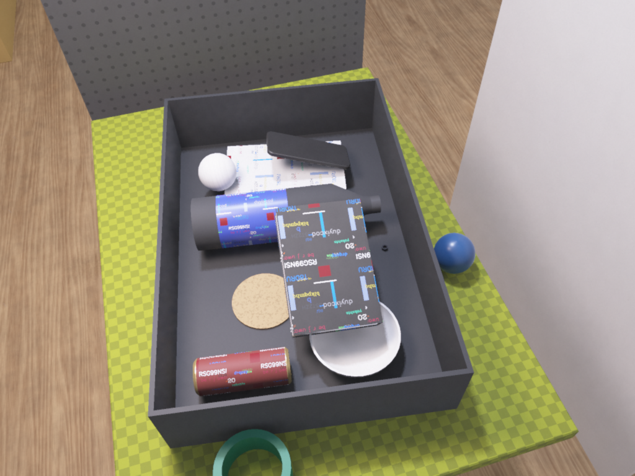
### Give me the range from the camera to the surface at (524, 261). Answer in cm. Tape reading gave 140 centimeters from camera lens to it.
140 centimeters.

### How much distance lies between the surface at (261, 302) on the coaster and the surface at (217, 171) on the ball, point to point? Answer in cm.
23.5 centimeters.

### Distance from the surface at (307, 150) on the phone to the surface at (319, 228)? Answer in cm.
23.2 centimeters.

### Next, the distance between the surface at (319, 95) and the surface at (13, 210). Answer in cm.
128.1 centimeters.

